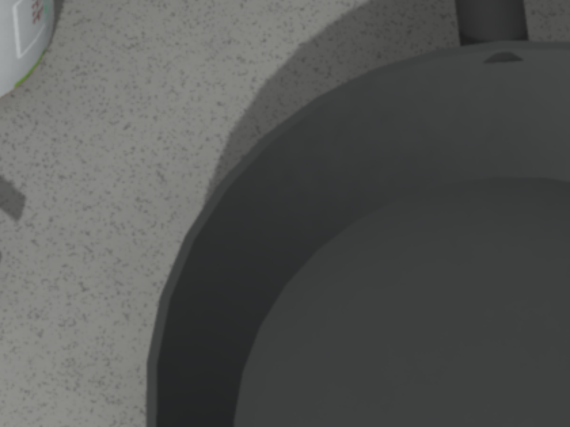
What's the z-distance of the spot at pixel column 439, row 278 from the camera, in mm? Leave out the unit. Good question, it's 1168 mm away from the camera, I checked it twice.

1168

